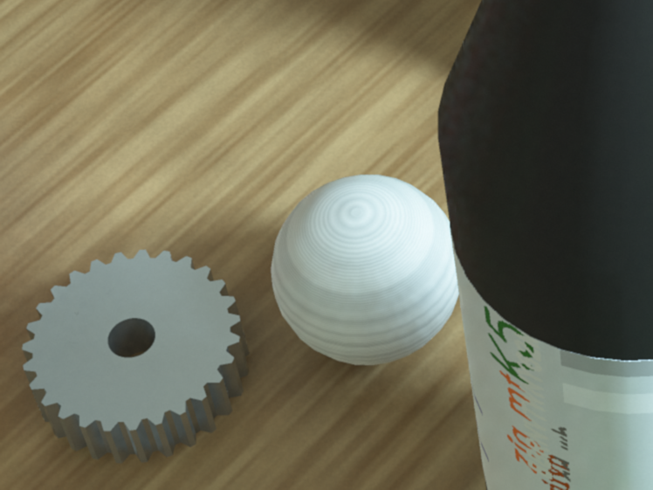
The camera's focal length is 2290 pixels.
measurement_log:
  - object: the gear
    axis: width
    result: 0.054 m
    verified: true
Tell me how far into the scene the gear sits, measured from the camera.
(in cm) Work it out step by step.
True span = 5.4 cm, as given
Opposite edges: (31, 390), (241, 323)
Span in pixels = √((241 - 31)² + (390 - 323)²) = 220 px
Distance = focal length · true span / span in pixels = 2290 · 5.4 / 220 = 56.2 cm
